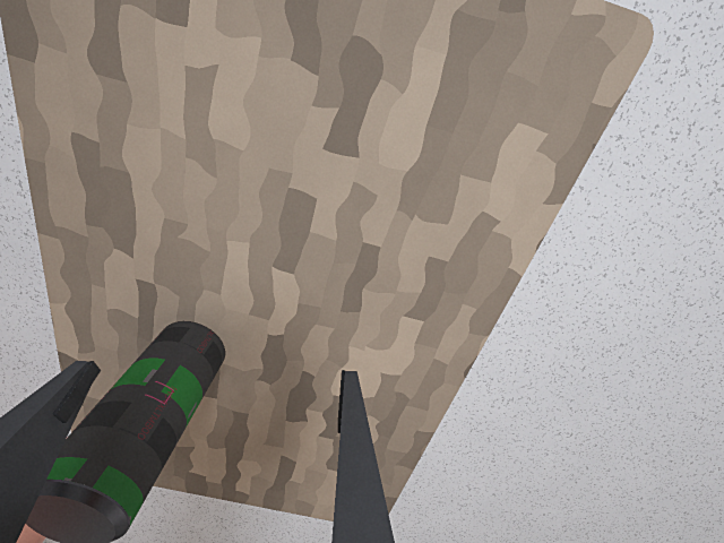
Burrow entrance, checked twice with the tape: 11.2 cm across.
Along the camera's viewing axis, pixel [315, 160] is 21.7 cm out.
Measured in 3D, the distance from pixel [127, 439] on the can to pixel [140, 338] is 12.1 cm.
